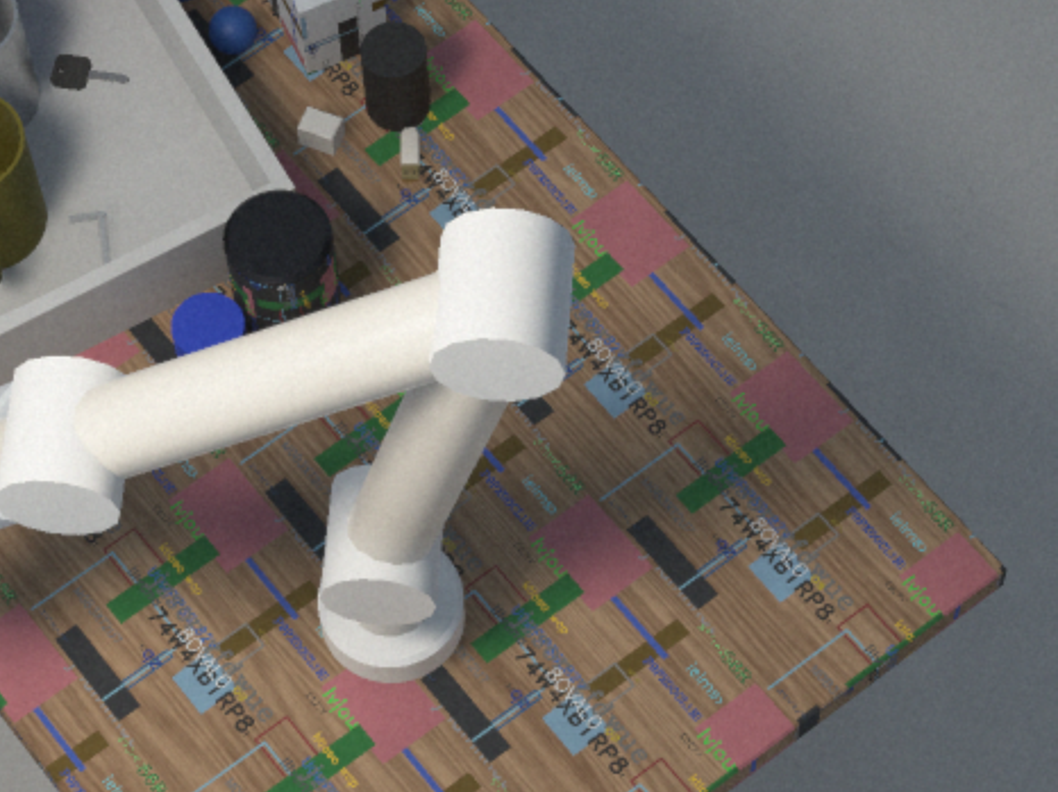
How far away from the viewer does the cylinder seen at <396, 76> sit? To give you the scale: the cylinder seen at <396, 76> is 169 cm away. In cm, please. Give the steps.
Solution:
Depth = 169.0 cm, as given
No estimate is needed, so the answer is 169.0 cm.
